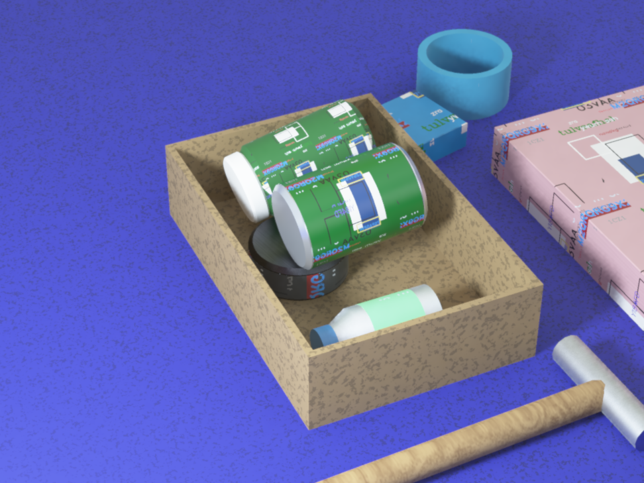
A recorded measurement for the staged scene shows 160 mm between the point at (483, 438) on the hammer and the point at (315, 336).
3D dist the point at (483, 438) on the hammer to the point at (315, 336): 160 mm.
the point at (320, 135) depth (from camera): 1331 mm.
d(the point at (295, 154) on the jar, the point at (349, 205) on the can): 102 mm.
